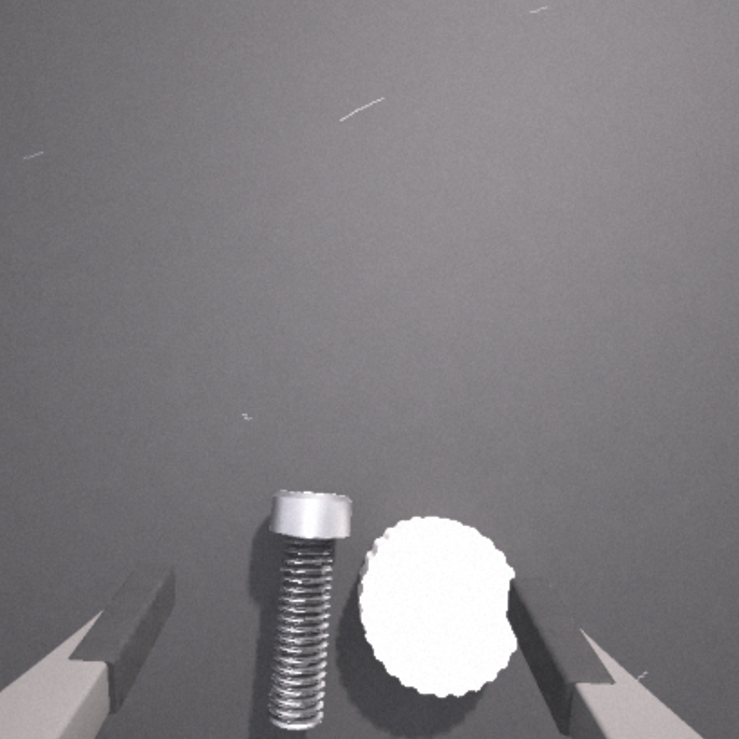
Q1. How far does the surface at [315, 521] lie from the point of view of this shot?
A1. Estimated at 6.8 inches.

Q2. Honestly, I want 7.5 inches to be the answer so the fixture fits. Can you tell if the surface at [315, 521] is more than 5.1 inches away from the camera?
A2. Yes.

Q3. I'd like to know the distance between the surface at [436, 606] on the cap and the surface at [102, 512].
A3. Close to 5.5 inches.

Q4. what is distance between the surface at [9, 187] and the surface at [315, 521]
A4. That's roughly 8.8 inches.

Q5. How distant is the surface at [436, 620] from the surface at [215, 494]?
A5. Estimated: 3.9 inches.

